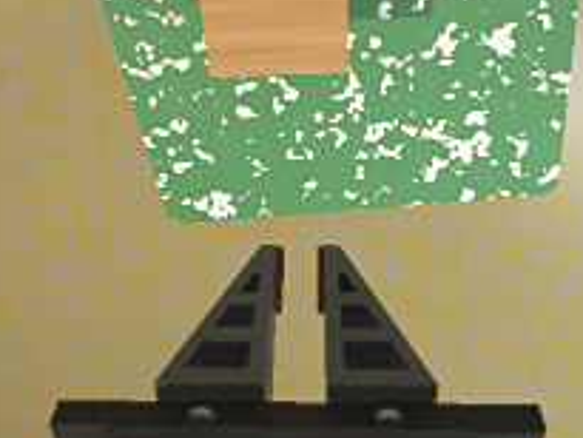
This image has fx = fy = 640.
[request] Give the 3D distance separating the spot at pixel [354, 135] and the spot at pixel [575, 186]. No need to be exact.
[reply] 13 centimetres
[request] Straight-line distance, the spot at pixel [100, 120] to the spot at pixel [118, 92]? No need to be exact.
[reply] 2 centimetres
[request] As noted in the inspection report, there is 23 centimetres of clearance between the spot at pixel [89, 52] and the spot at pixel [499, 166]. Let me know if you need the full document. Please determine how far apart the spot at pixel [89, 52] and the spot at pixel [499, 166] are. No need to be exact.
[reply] 23 centimetres
